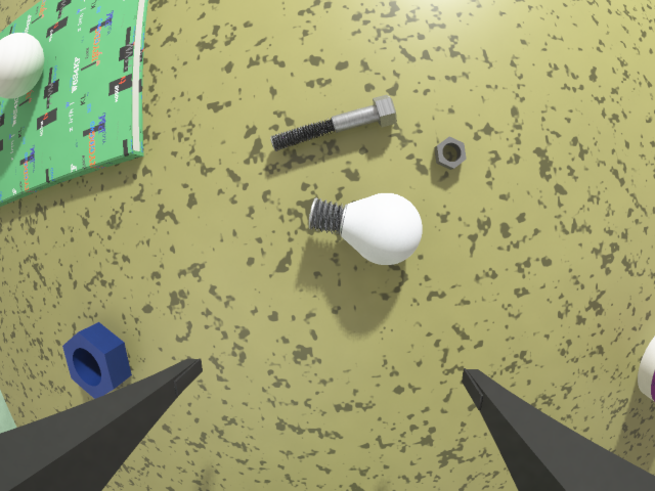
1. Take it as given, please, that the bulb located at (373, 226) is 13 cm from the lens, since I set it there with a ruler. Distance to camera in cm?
13
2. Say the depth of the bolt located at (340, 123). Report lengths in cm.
14.5
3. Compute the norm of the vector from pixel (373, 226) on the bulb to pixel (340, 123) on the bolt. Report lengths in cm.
5
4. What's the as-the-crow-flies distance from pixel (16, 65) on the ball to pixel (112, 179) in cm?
10.1
